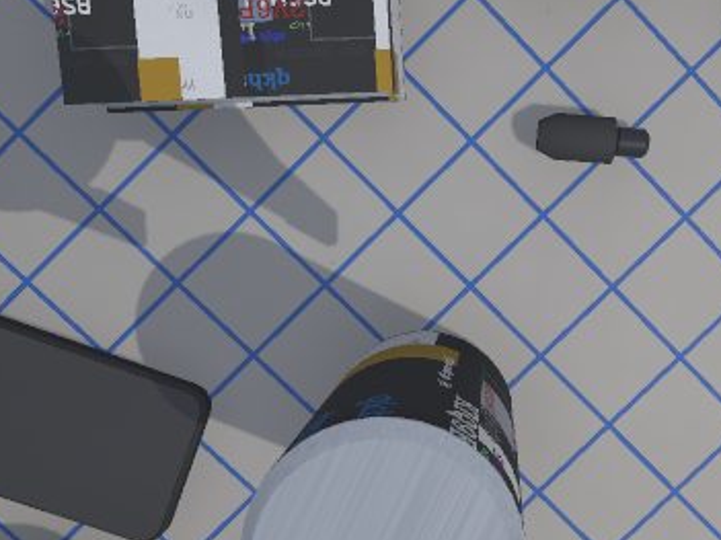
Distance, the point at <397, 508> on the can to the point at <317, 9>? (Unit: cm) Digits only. 17.1
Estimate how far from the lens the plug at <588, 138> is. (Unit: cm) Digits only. 23.1
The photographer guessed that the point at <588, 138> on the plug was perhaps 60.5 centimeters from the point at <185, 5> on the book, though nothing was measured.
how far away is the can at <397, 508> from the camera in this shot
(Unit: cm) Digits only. 16.7
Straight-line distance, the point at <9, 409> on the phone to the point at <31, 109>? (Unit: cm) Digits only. 12.1
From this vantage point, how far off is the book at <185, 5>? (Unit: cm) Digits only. 24.8
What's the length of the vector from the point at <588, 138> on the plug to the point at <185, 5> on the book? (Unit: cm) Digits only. 15.3
